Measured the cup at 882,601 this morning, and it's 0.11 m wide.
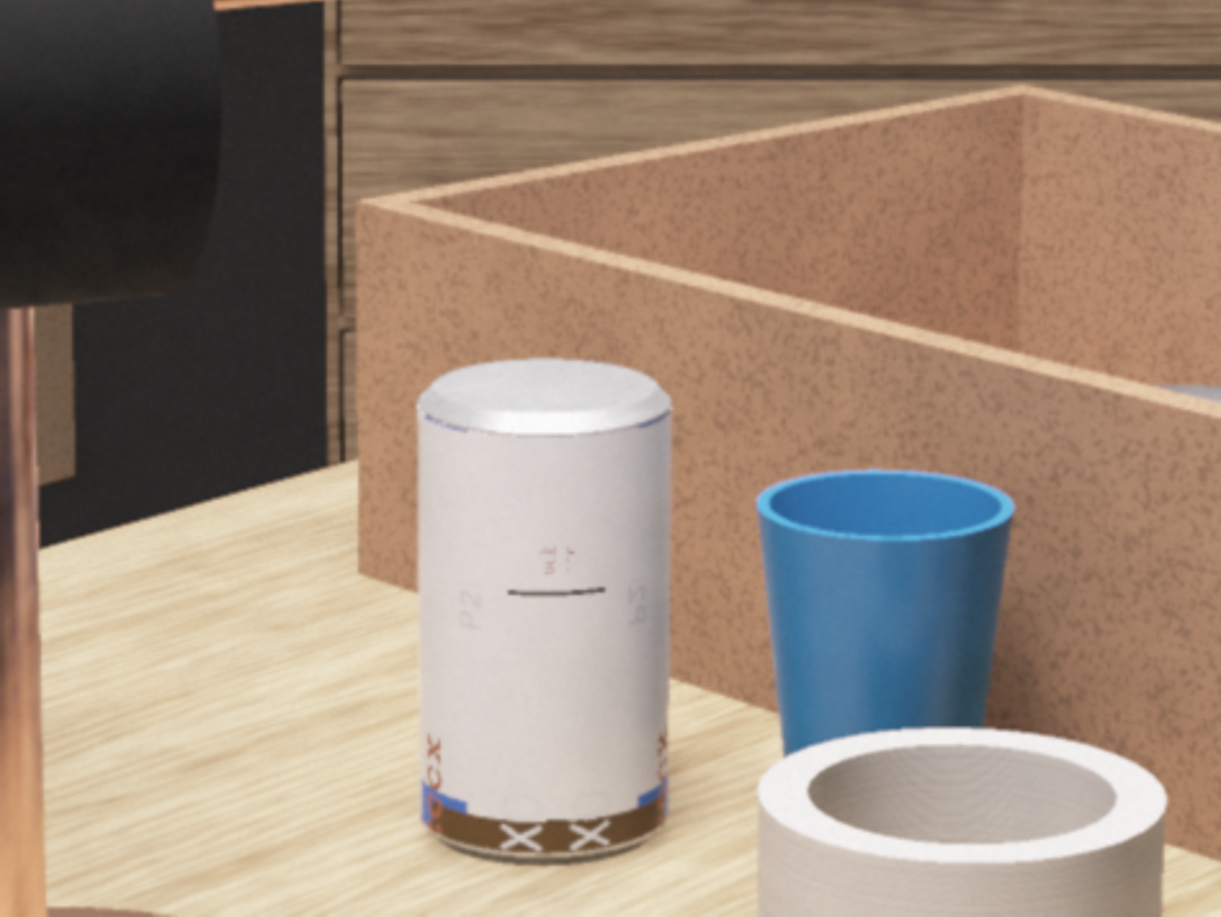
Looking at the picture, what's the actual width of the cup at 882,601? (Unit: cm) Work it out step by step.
Actual span: about 11.0 cm (as stated)
No estimate is needed, so the answer is 11.0 cm.
